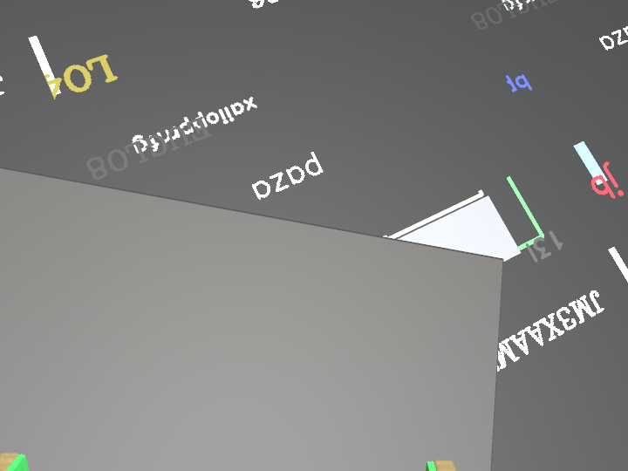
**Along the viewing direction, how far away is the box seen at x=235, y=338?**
That's 14.8 centimetres.

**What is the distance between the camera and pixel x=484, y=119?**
About 22.3 centimetres from the camera.

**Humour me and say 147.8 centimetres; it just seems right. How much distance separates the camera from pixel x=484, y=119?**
Close to 22.3 centimetres.

